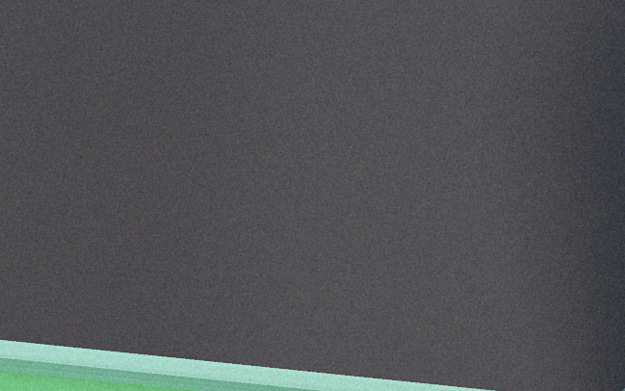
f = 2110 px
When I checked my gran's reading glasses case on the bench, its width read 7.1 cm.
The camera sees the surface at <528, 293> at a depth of 29.3 cm.
